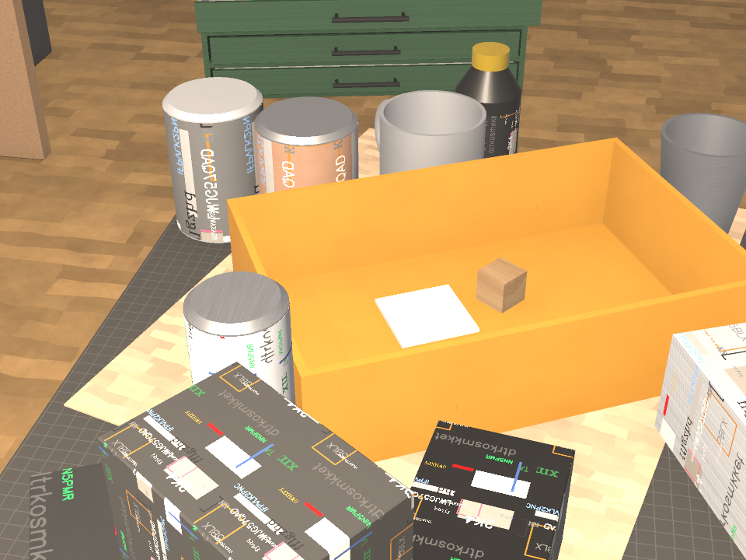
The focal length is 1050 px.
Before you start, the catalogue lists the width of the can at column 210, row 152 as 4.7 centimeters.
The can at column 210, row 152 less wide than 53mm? Yes
